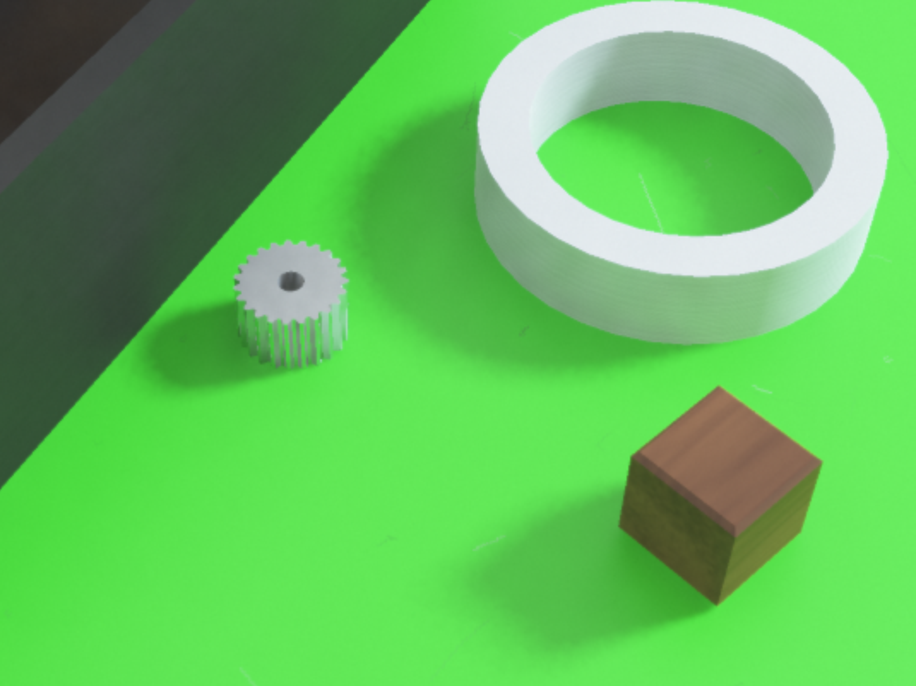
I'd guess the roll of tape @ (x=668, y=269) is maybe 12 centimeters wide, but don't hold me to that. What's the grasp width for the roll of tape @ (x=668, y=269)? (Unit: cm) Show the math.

Distance from the camera ≈ 42.5 cm
Opposite edges: (477, 139), (876, 205)
Apparent size = √((876 − 477)² + (205 − 139)²) = 404 px
Focal length ≈ 1740 px
True size = distance from the camera × apparent size / focal length = 42.5 × 404 / 1740 = 9.9 cm
